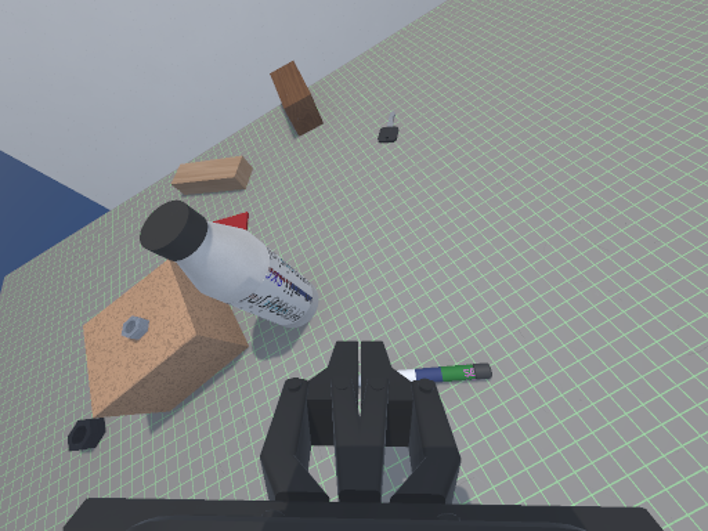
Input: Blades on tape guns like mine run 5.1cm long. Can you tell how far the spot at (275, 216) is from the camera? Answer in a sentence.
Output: Relative to the camera, the spot at (275, 216) sits at a depth of 32cm.
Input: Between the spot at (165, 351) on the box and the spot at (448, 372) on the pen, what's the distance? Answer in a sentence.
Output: The vector from the spot at (165, 351) on the box to the spot at (448, 372) on the pen has a length of 21.3cm.
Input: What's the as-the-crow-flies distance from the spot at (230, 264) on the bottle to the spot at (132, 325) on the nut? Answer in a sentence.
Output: The vector from the spot at (230, 264) on the bottle to the spot at (132, 325) on the nut has a length of 13.3cm.
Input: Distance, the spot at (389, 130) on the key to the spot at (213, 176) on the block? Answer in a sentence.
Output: Between the spot at (389, 130) on the key and the spot at (213, 176) on the block, the distance is 23.2cm.
